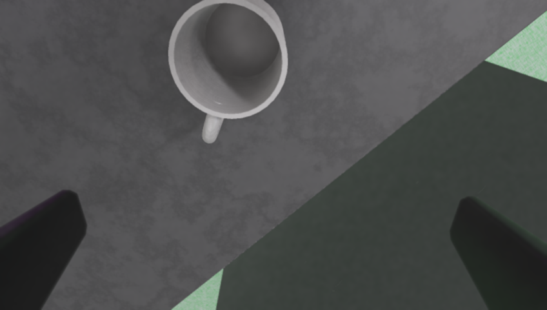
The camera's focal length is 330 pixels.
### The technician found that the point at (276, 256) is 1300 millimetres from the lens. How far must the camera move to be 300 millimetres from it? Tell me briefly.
That would be 1000 millimetres.

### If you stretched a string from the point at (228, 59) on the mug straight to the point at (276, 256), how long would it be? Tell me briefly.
I get 1074 millimetres.

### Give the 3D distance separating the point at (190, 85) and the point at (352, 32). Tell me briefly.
Straight line: 187 millimetres.

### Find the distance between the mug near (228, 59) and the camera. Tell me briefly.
353 millimetres from the camera.

